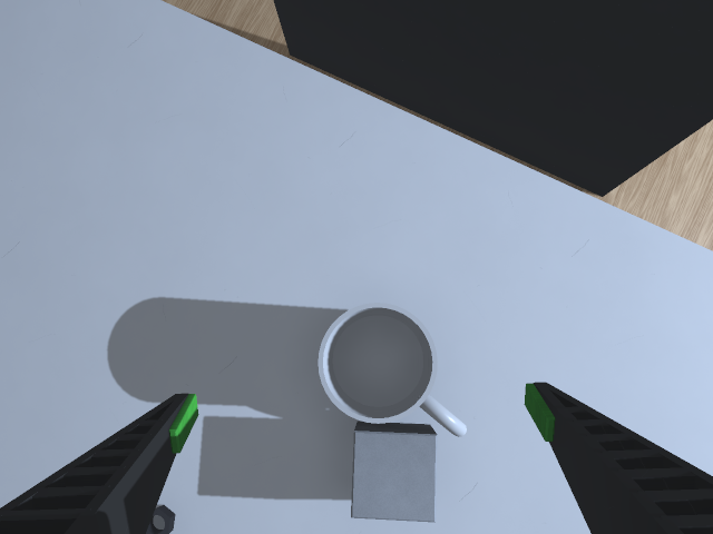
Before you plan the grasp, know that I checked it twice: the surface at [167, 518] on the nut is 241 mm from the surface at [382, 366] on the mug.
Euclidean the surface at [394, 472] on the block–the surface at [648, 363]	266 mm
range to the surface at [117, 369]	546 mm
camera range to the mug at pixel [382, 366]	531 mm
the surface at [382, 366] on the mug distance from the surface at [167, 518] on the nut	241 mm
